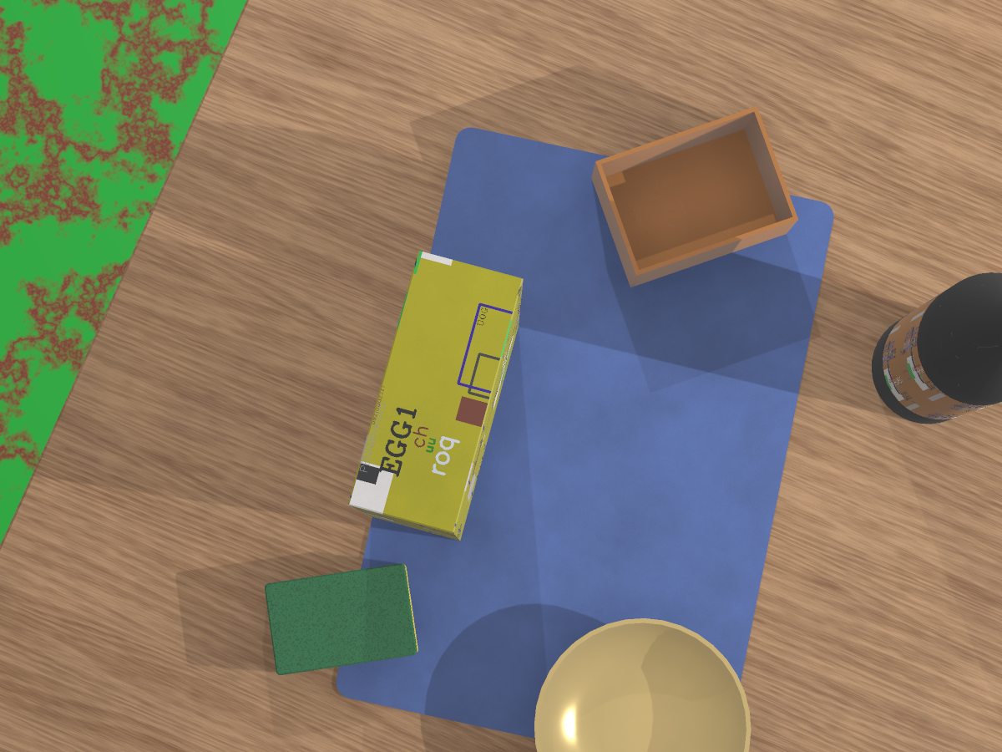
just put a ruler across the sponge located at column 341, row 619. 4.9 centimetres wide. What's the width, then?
4.9 centimetres
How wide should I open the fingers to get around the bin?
9.6 centimetres wide.
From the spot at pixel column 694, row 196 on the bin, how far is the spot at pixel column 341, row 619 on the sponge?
I get 30.1 centimetres.
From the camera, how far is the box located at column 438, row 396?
93.7 centimetres from the camera.
